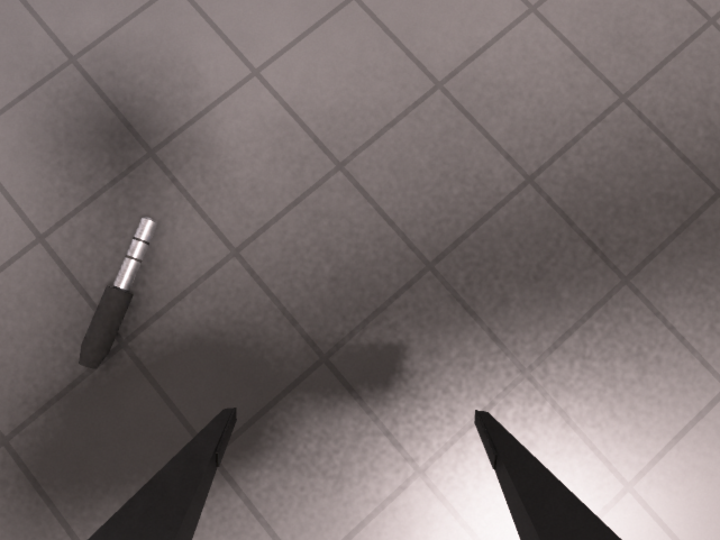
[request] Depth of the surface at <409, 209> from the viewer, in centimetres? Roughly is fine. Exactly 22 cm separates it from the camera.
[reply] 22 cm
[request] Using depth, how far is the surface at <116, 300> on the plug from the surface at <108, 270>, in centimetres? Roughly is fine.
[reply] Around 2 cm
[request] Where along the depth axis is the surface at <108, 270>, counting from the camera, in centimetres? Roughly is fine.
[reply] Around 22 cm
